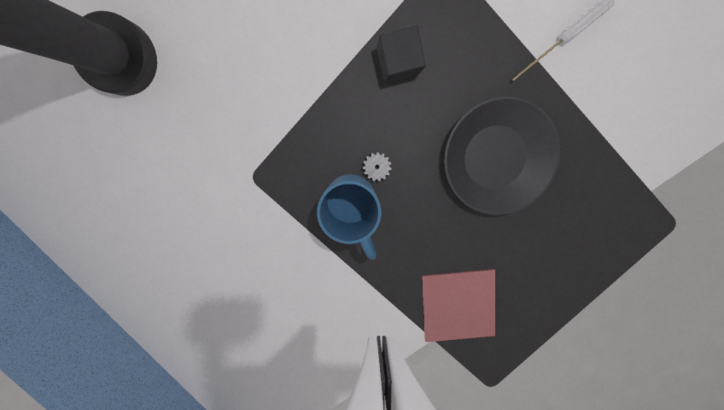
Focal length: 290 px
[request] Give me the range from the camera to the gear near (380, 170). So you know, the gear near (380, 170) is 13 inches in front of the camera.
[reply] That's given as 13 inches.
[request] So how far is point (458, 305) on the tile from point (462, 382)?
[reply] 48.7 inches
